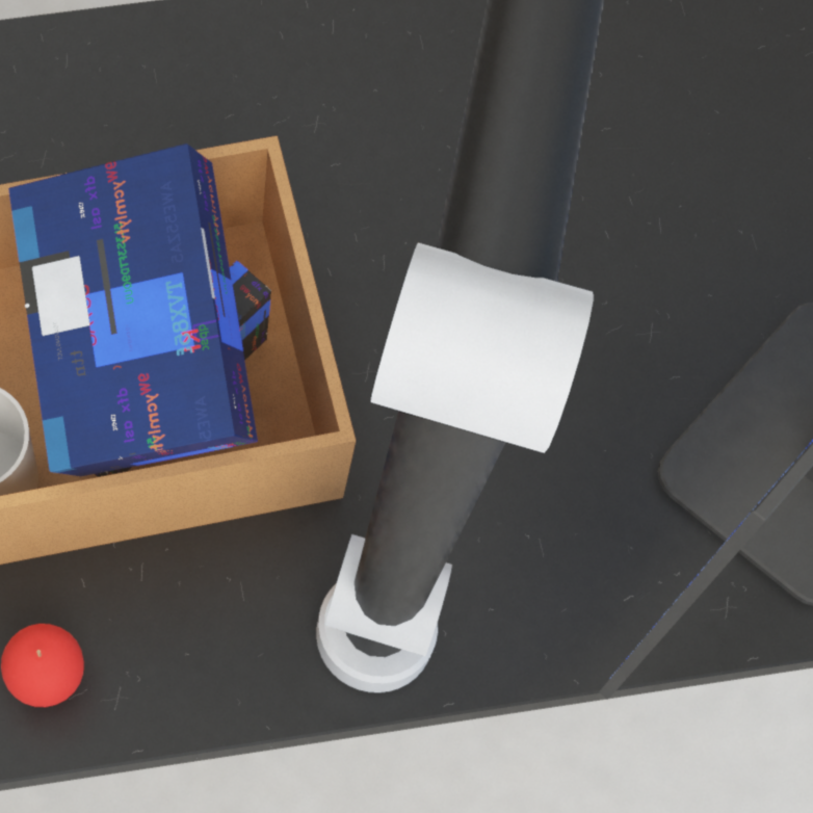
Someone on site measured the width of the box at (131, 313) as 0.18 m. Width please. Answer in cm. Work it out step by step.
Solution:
True span ~ 18.0 cm (given)
There's nothing to calculate: the width is 18.0 cm.
